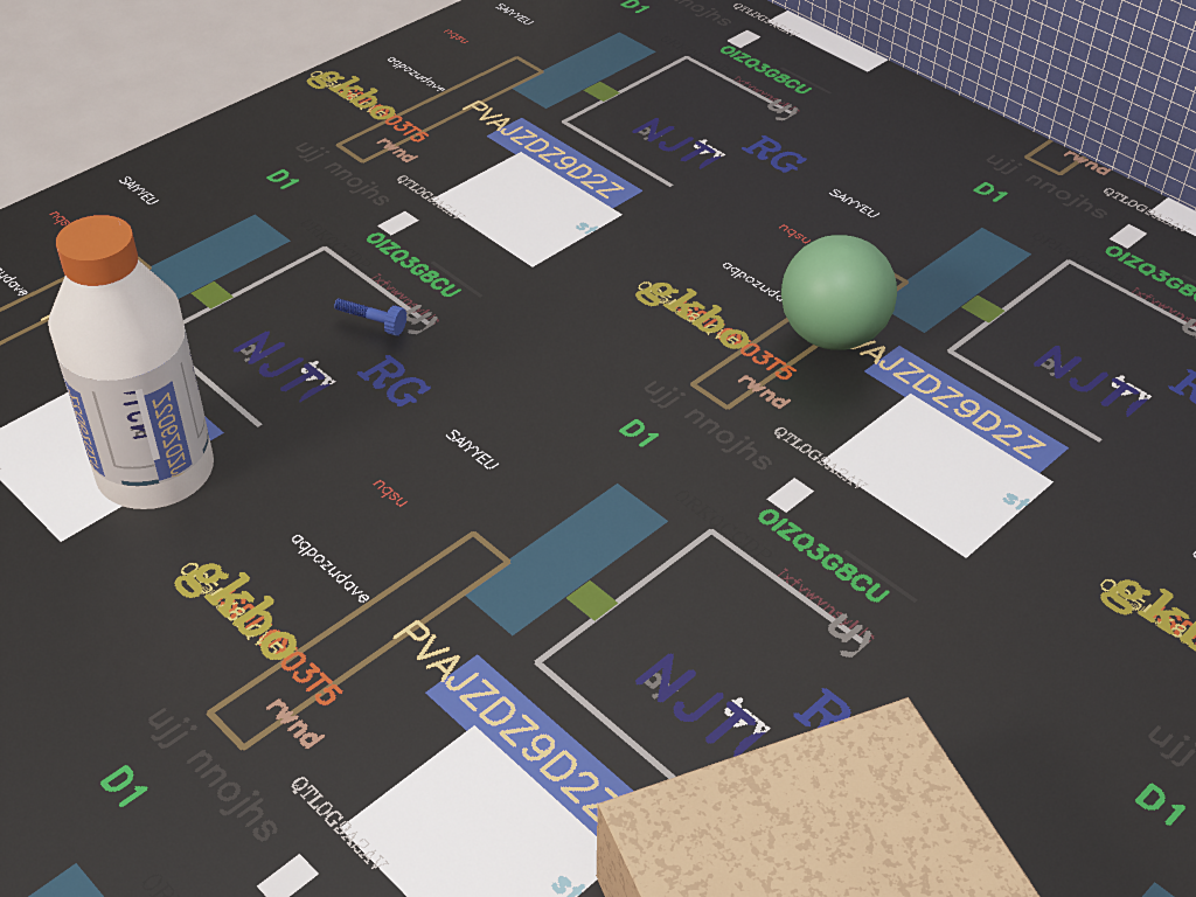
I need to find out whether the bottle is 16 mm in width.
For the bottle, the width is 53 mm.
